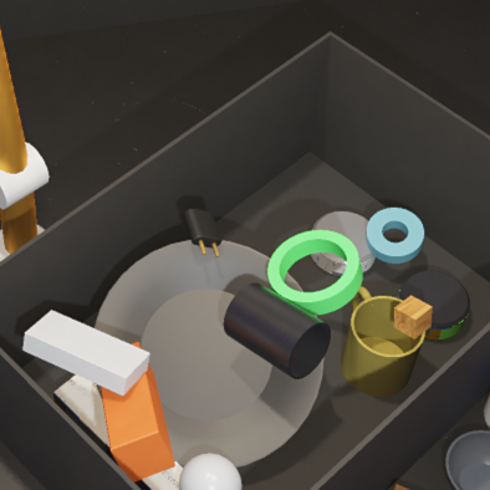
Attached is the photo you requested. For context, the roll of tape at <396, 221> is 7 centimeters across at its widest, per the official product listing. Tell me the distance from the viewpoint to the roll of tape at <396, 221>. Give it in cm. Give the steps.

Physical span ≈ 7.0 cm (given)
Edge pixels: (367, 235), (423, 235)
Span in pixels = 423 − 367 = 56 px
Focal length ≈ 1180 px
Distance = focal length × physical span ÷ span in pixels = 1180 × 7.0 ÷ 56 = 147.5 cm
